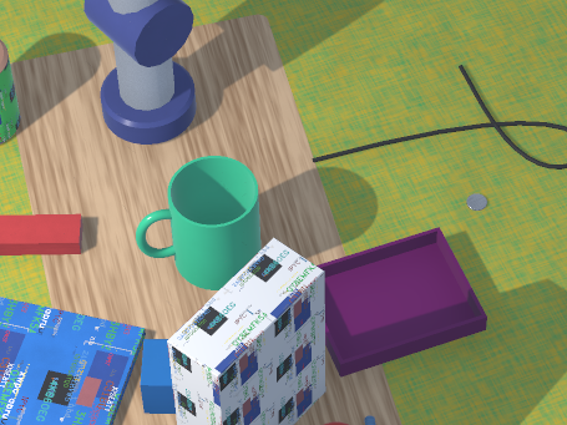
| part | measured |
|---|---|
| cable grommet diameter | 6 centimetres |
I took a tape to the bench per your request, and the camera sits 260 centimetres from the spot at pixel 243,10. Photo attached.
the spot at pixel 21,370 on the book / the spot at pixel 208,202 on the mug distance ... 30 centimetres
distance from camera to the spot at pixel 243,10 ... 260 centimetres
